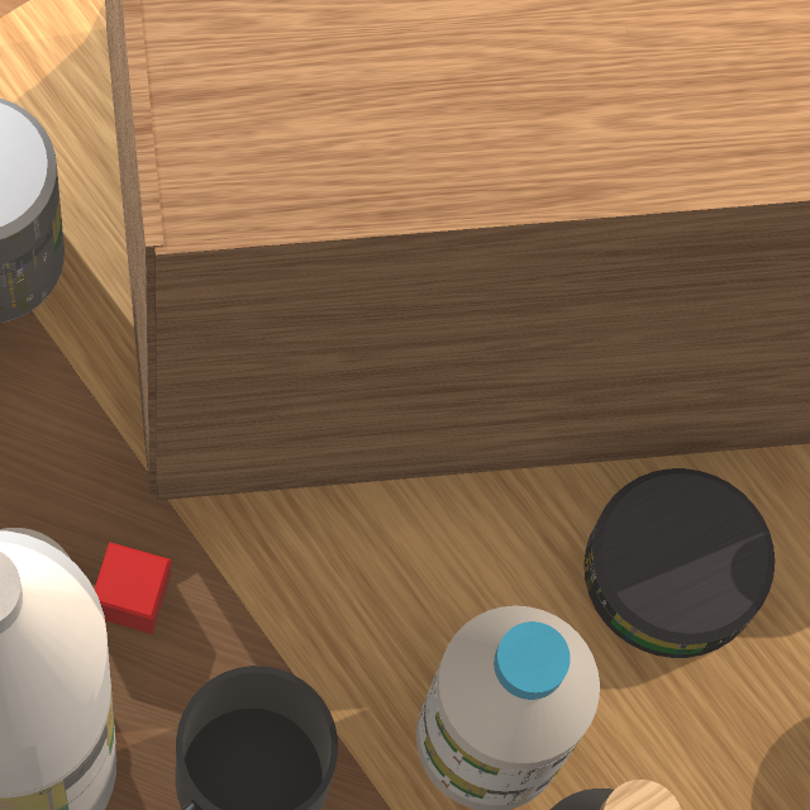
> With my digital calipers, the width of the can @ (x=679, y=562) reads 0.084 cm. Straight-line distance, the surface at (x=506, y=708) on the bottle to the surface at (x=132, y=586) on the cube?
Roughly 0.206m.
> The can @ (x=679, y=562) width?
0.084 cm can't be right. It looks like about 0.084m.
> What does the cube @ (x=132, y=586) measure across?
Roughly 0.032m.
